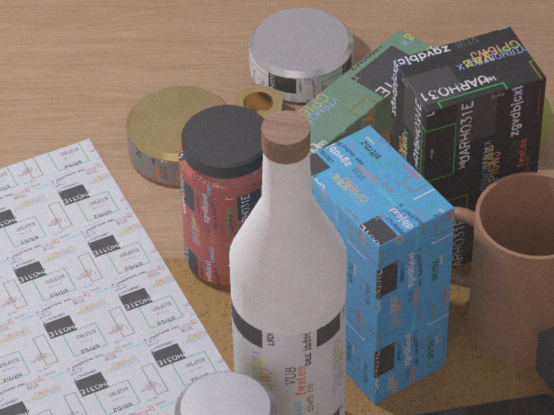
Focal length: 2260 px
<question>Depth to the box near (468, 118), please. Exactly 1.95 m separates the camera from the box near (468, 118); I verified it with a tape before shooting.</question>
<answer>1.95 m</answer>
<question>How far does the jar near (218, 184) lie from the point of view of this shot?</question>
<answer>1.97 m</answer>
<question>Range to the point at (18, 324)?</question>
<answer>2.05 m</answer>
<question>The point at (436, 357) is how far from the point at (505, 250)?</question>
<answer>0.13 m</answer>
